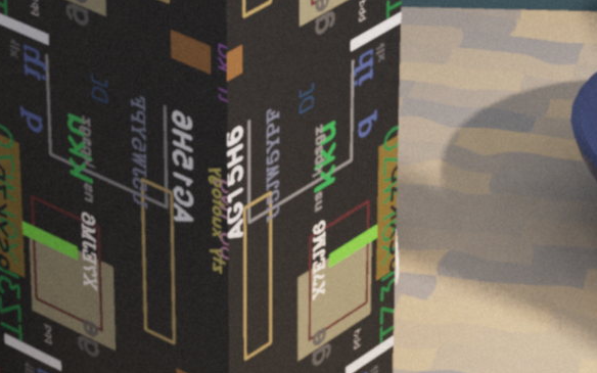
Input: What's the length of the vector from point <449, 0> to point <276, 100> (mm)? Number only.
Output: 294
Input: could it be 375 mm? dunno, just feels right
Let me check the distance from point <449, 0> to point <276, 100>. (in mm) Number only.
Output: 294
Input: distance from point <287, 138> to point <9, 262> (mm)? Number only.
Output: 99
